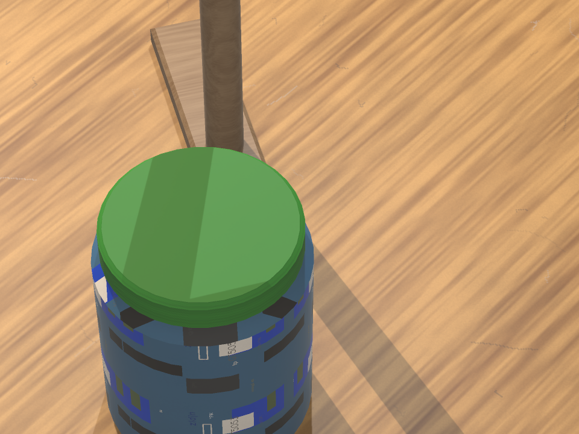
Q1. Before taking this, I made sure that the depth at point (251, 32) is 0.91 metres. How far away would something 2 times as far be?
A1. 1.82 metres.

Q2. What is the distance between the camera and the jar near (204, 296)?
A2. 0.694 metres.

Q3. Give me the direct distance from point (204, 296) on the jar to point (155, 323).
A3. 0.022 metres.

